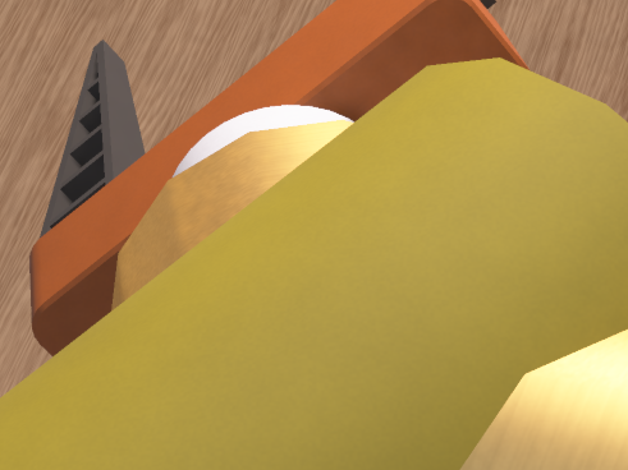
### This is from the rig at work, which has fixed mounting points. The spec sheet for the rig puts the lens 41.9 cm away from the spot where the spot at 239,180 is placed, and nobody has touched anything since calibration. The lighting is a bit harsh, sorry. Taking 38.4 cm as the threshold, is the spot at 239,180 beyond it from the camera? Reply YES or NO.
YES

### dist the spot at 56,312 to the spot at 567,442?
21.5 cm

